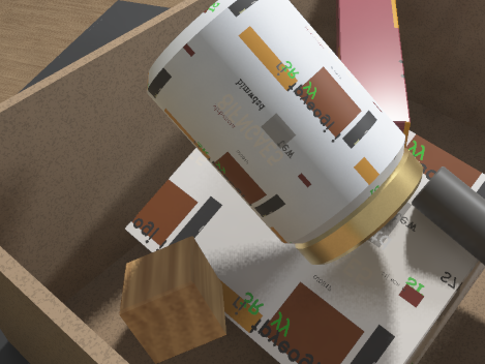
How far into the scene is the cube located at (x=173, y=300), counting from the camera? 0.314 m
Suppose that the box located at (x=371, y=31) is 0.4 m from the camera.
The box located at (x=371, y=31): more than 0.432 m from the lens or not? no
